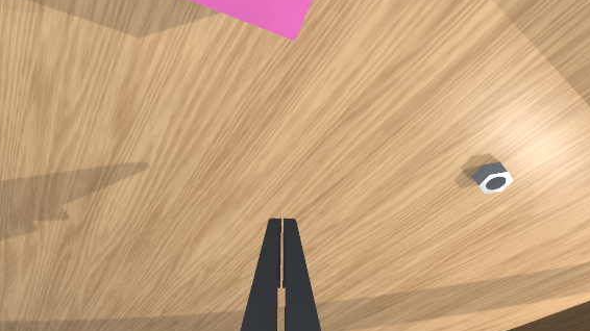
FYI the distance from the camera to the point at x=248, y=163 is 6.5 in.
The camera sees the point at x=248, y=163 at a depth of 6.5 in.
